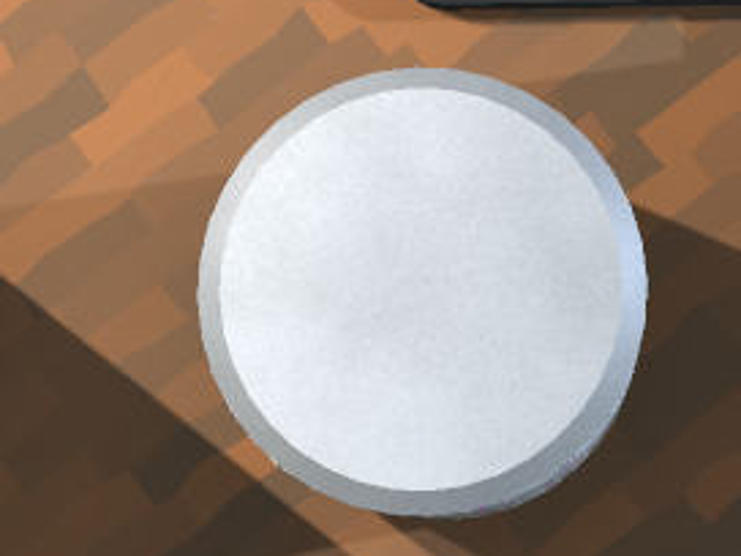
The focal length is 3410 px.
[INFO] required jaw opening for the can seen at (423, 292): 73 millimeters
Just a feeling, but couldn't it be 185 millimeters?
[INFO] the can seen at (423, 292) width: 73 millimeters
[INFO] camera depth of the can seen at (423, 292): 558 millimeters
